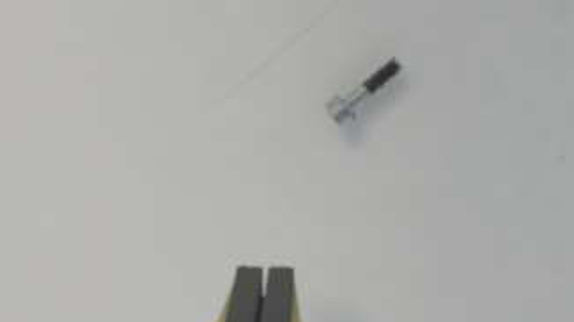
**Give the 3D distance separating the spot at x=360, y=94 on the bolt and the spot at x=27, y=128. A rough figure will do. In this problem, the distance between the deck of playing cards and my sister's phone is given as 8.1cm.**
About 8cm

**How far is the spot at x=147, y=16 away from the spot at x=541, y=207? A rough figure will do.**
About 11cm

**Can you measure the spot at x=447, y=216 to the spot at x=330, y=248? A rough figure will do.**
About 3cm

